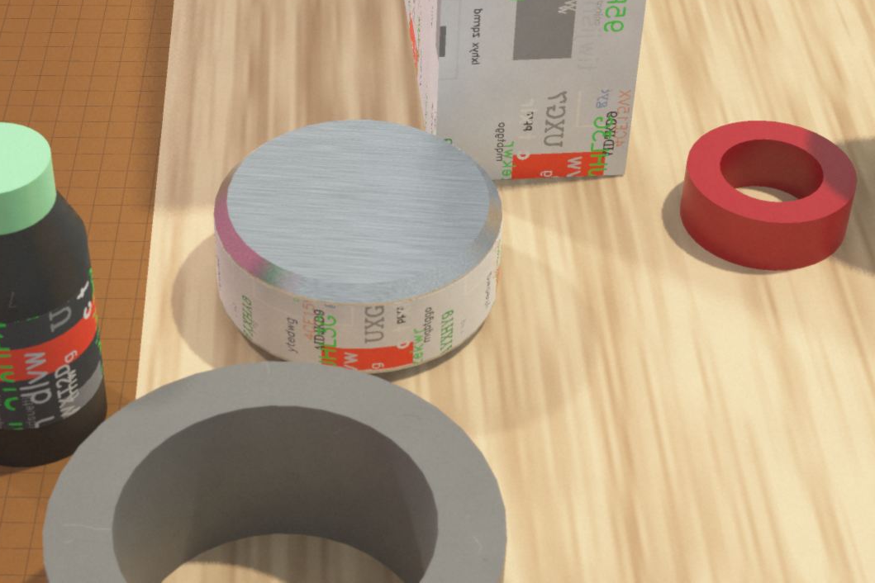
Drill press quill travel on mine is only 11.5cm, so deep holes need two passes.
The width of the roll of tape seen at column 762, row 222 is 5.1cm.
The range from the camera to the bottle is 47.3cm.
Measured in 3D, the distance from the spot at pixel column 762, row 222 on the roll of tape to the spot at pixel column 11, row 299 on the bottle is 23cm.
